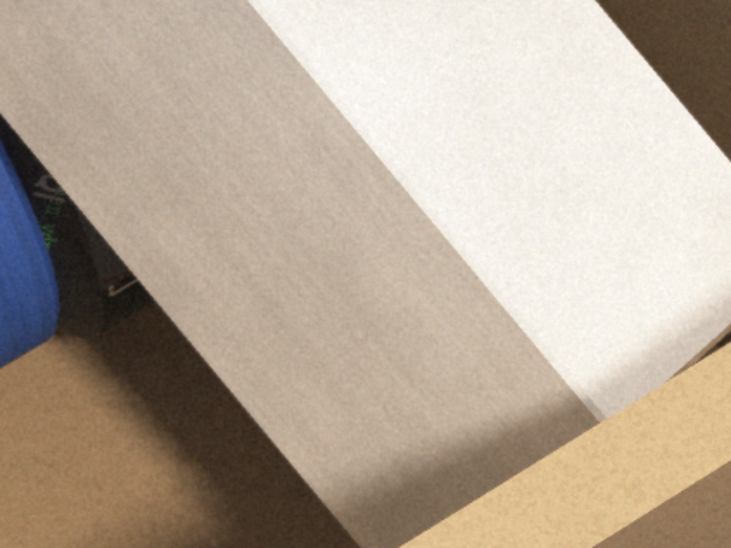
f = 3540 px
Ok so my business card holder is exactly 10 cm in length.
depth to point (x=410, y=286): 49.2 cm
